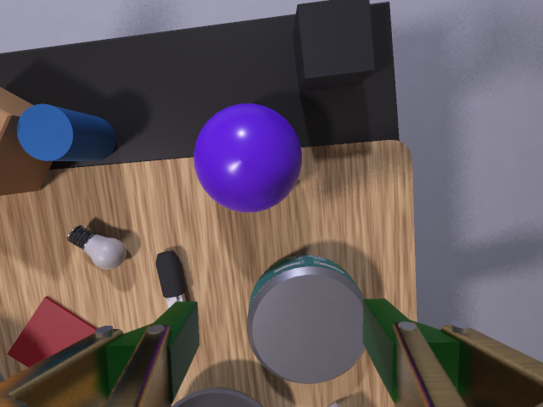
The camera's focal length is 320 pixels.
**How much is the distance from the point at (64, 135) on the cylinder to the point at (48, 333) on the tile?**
roughly 0.164 m

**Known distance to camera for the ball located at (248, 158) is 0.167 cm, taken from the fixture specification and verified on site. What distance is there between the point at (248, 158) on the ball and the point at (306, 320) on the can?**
Approximately 0.117 m.

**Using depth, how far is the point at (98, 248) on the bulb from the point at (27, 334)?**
I'd say 0.103 m.

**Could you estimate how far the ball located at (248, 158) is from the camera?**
0.167 cm can't be right. It looks like about 0.167 m.

